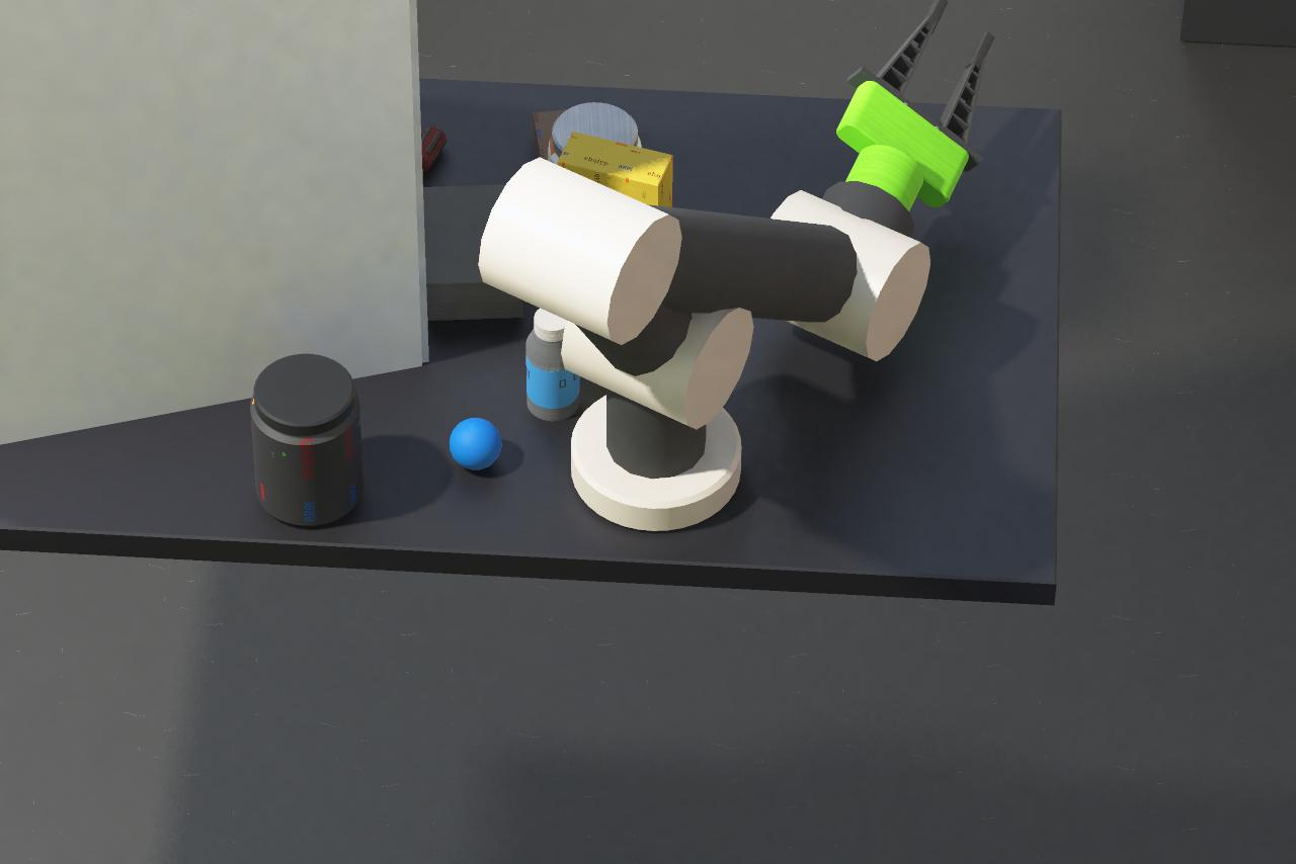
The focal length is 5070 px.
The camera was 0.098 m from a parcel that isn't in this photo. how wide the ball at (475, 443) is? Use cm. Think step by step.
Depth ≈ 413.4 cm
Edge pixels: (450, 444), (500, 444)
Size in pixels = 500 - 450 = 50 px
Real size = depth × size in pixels / focal length = 413.4 × 50 / 5070 = 4.1 cm
